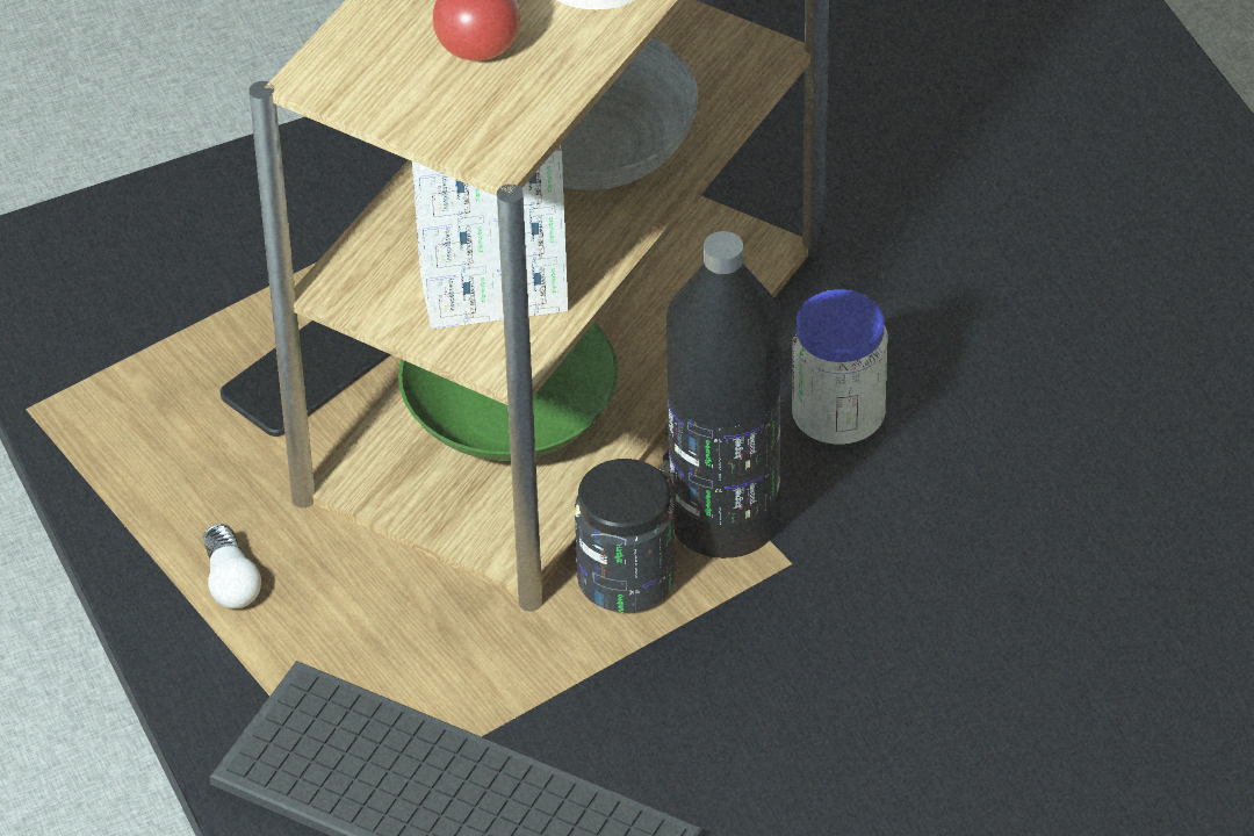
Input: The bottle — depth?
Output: 3.69 m.
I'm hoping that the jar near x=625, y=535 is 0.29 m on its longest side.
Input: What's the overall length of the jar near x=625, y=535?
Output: close to 0.12 m
